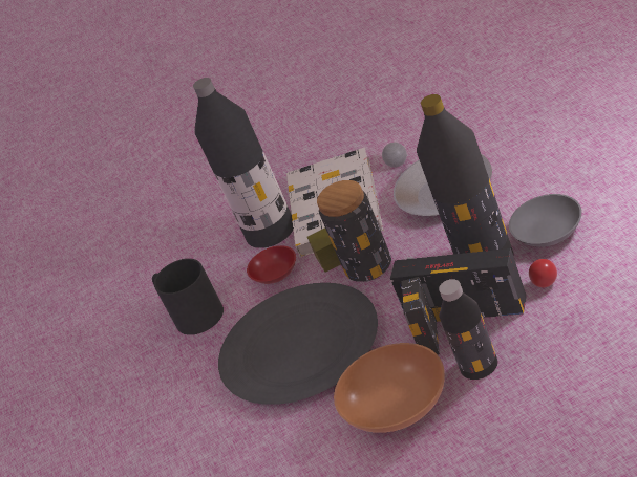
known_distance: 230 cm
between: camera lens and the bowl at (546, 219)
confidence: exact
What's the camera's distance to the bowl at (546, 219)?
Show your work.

Distance from the camera = 230.0 cm, as given
So the depth is 230.0 cm.
